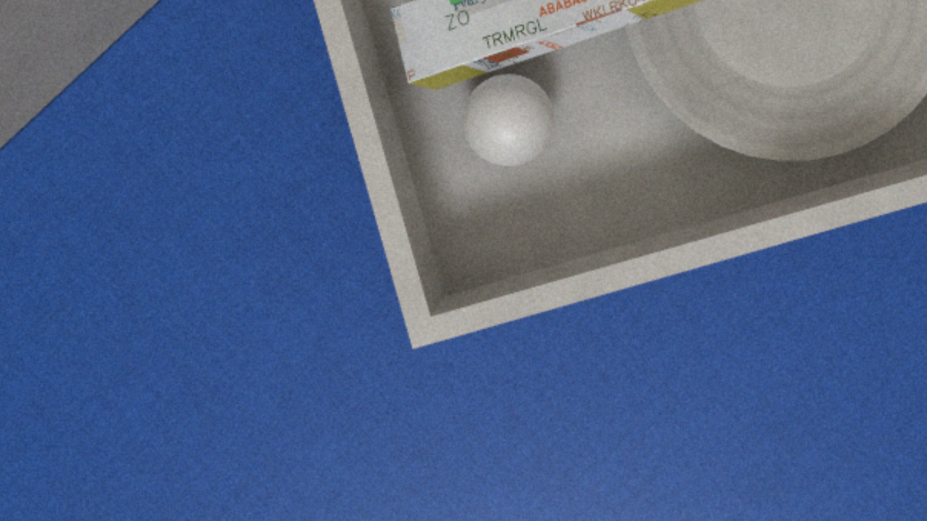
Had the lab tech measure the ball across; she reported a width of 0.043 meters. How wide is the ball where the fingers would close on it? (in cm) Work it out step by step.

Actual size ≈ 4.3 cm (as stated)
Answer: 4.3 cm
